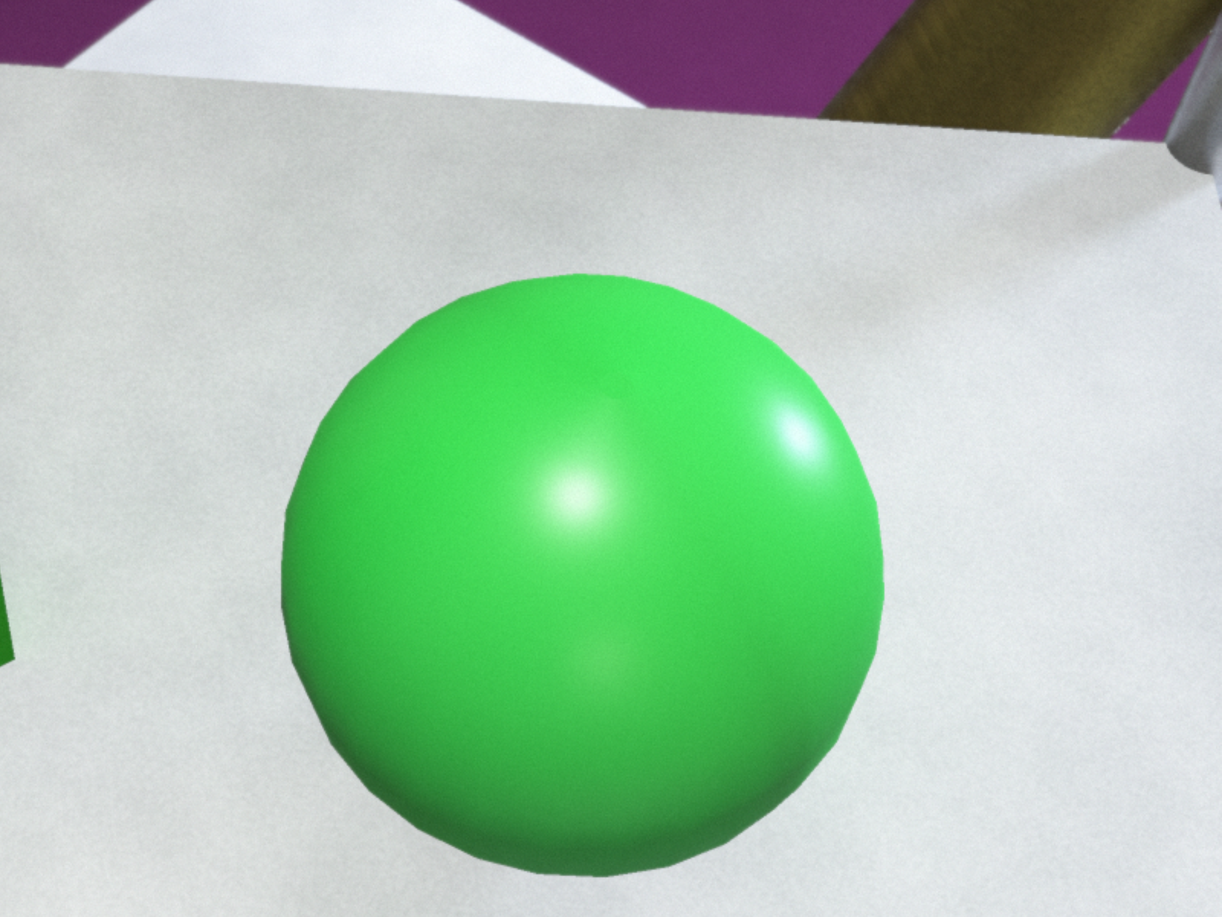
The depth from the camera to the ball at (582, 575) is 23.3cm.
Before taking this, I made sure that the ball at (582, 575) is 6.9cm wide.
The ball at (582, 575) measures 6.9cm across.
